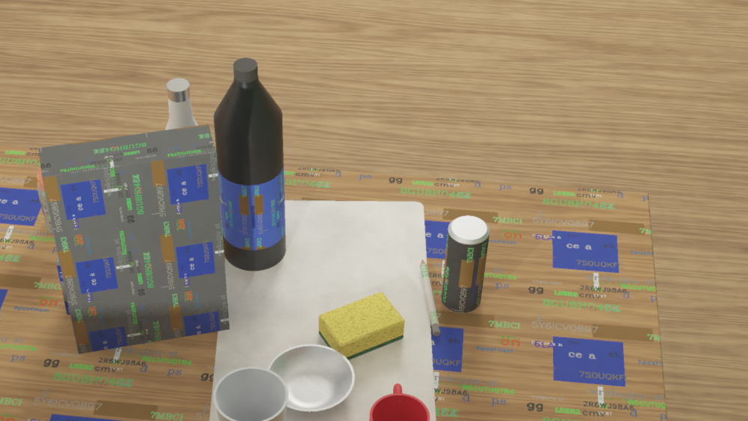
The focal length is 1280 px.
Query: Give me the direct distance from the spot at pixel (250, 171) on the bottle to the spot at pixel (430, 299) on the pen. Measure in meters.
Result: roughly 0.3 m
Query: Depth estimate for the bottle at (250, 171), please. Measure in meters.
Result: roughly 1.6 m
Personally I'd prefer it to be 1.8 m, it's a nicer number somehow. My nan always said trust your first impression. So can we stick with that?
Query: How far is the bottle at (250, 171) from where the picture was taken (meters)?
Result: roughly 1.6 m
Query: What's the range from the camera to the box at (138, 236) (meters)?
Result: roughly 1.5 m
